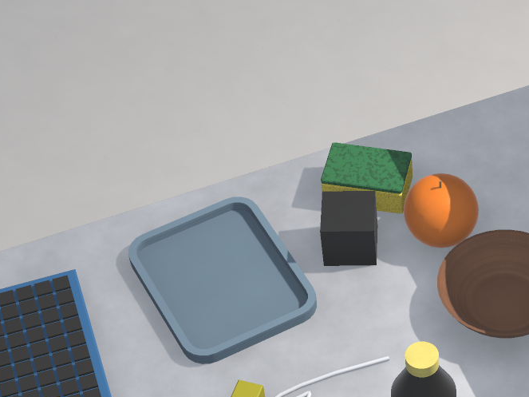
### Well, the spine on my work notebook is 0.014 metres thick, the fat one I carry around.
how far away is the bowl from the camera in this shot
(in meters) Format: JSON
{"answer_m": 1.87}

